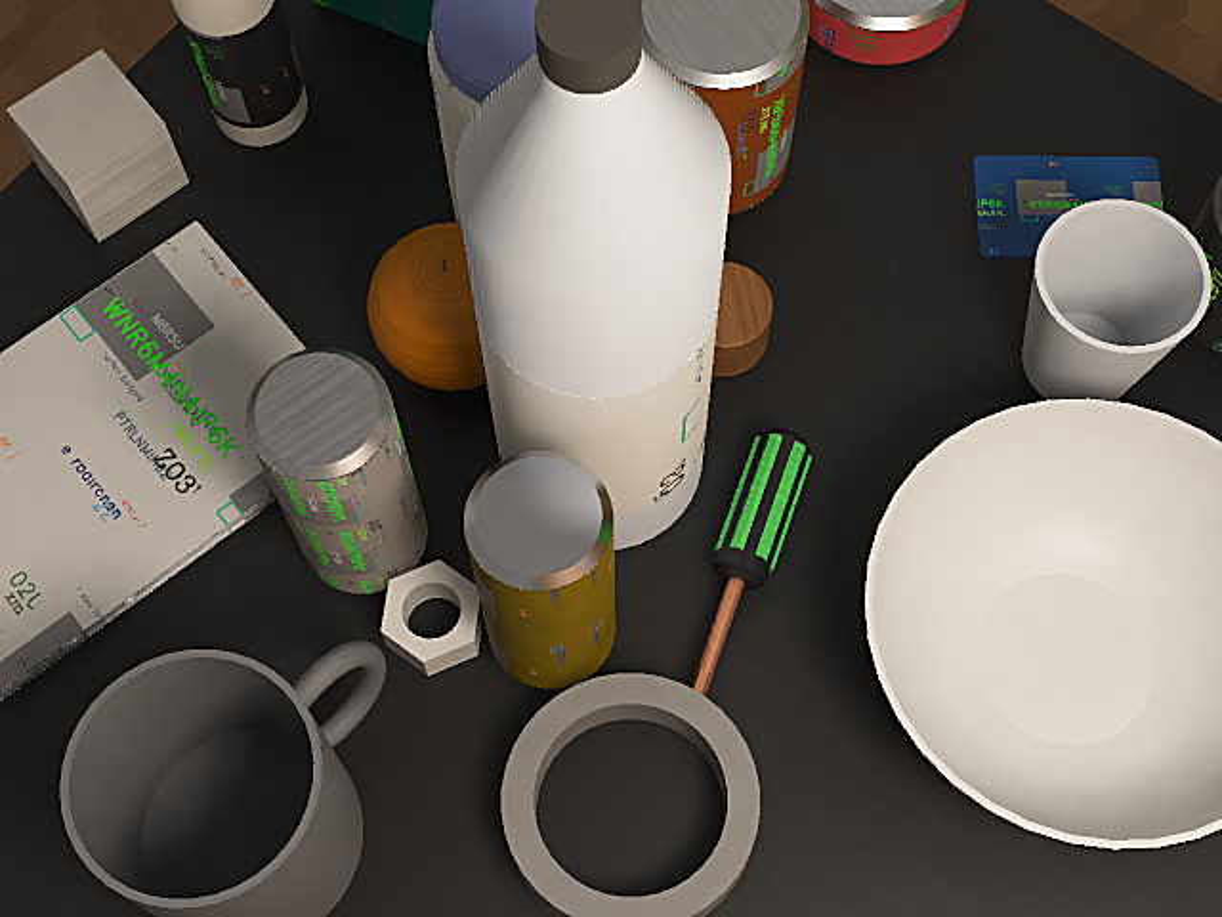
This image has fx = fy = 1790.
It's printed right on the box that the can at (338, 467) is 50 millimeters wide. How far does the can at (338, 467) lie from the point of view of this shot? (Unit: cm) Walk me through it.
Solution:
True size = 5.0 cm (as stated)
Opposite edges: (280, 499), (402, 440)
Size in pixels = sqrt((402 - 280)^2 + (499 - 440)^2) = 136 px
Depth = focal length * true size / size in pixels = 1790 * 5.0 / 136 = 65.8 cm
